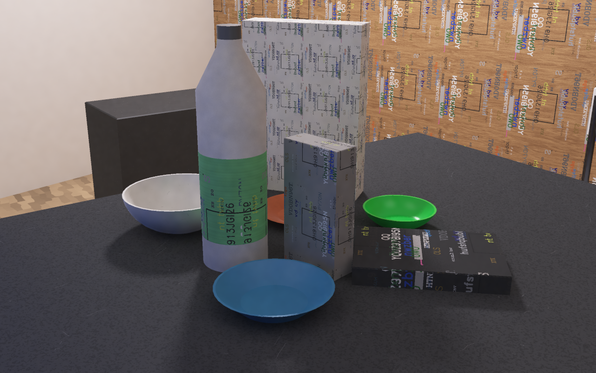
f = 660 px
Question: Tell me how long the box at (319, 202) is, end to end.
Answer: 6.6 in

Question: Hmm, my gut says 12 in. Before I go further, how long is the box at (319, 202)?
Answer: 6.6 in

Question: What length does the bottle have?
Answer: 11.9 in

